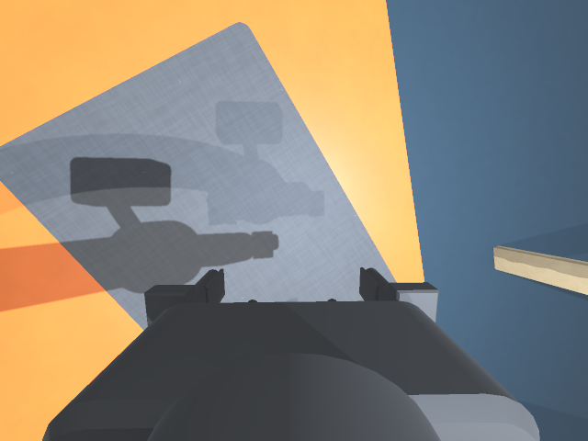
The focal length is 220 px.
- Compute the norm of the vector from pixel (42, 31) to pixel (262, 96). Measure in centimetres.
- 21.1 cm
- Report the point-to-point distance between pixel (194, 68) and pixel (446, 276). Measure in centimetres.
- 148.8 cm
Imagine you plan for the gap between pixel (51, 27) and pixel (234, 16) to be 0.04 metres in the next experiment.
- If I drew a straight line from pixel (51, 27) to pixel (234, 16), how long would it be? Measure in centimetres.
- 17.5 cm
